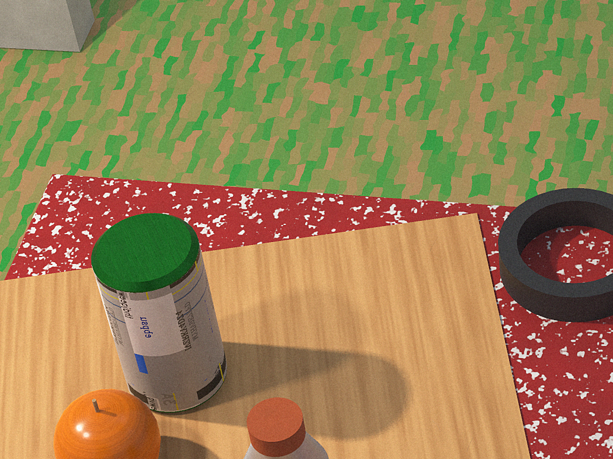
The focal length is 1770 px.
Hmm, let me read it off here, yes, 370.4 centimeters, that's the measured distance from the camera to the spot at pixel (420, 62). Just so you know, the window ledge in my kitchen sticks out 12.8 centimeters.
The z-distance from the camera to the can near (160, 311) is 141.6 centimeters.
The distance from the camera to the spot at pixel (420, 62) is 370.4 centimeters.
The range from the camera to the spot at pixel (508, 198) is 338.8 centimeters.
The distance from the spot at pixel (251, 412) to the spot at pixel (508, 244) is 39.3 centimeters.
